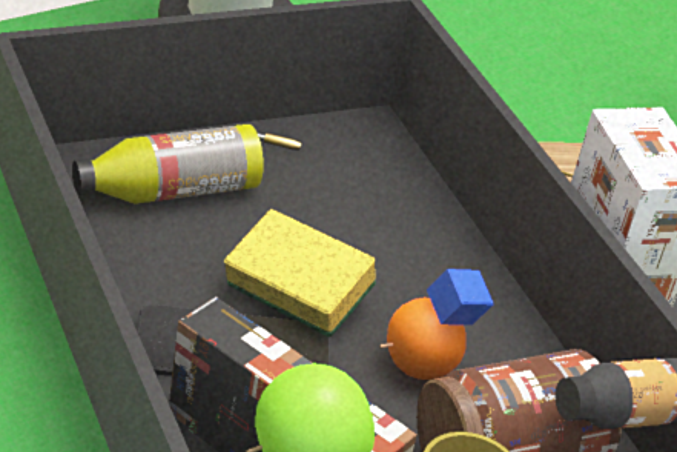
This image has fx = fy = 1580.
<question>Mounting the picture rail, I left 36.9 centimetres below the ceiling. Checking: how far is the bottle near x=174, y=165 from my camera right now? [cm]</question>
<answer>134.3 centimetres</answer>
